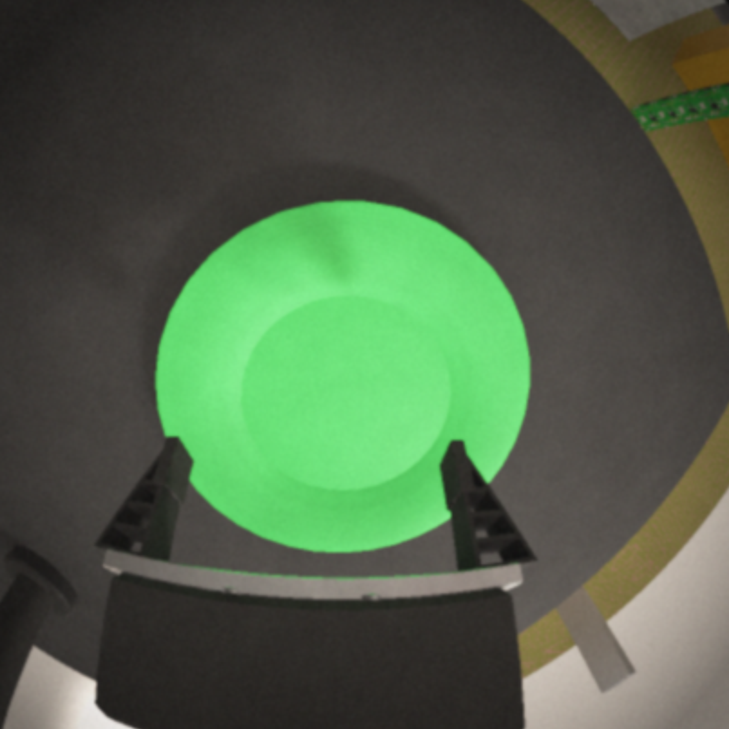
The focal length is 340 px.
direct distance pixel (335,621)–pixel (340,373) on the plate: 10.5 cm.
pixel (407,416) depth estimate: 16.1 cm.
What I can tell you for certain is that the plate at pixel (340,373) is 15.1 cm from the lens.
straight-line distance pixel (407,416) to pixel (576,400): 10.9 cm.
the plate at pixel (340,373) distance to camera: 15.1 cm.
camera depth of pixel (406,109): 12.2 cm.
